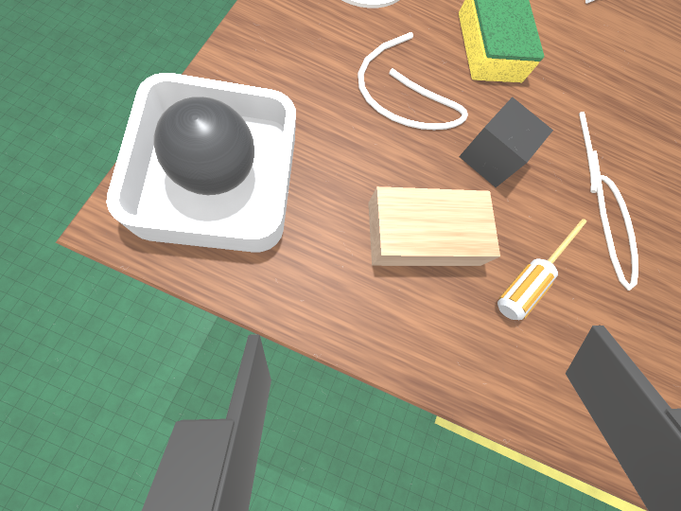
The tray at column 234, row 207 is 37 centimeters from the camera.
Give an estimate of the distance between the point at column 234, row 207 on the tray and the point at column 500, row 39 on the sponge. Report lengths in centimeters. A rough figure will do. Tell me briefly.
39 centimeters
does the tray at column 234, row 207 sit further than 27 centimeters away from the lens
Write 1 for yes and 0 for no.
1
